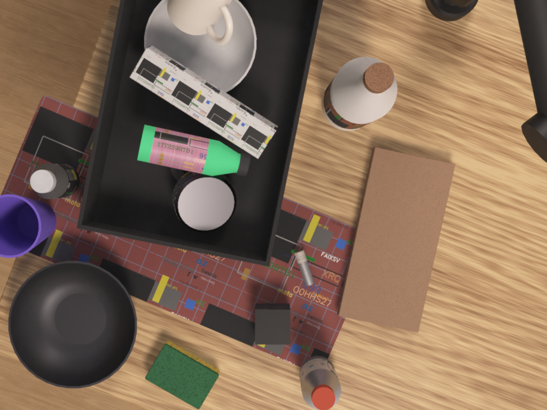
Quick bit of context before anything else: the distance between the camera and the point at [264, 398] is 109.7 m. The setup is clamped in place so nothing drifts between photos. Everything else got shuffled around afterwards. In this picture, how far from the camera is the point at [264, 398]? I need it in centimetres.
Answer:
It looks closer to 109.7 centimeters, so I'd double-check that 109.7 m.
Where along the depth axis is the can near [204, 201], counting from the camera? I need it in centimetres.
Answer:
103.2 centimeters
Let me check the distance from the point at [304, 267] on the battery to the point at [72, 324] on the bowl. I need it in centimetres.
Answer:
34 centimeters
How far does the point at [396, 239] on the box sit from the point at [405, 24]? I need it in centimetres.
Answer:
30.4 centimeters
